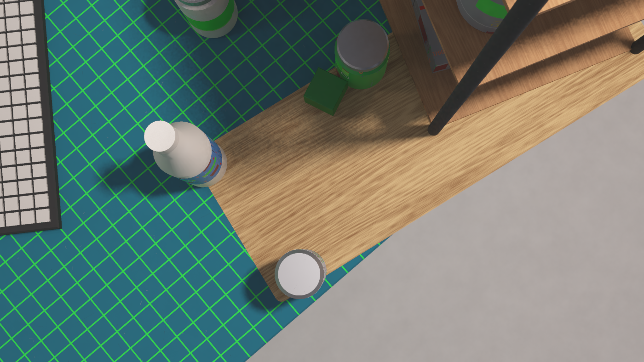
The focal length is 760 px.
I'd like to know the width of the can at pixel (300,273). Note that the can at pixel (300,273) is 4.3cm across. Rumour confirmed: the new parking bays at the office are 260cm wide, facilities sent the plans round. 4.3cm
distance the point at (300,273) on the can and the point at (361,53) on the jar Approx. 20.4cm
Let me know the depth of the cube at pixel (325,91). Approx. 72.9cm
